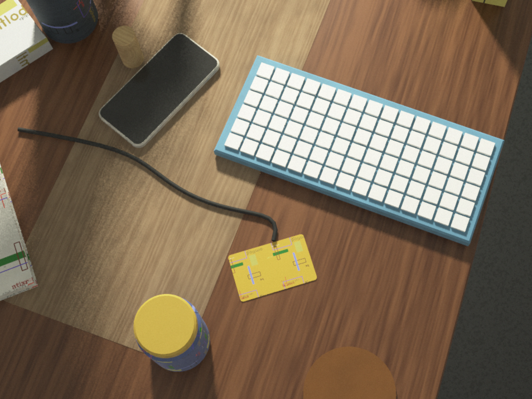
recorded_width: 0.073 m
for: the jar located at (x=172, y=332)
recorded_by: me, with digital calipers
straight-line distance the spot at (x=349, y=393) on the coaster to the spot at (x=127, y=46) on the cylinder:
0.543 m
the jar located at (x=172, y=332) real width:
0.073 m
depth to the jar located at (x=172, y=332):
0.89 m
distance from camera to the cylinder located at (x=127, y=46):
1.069 m
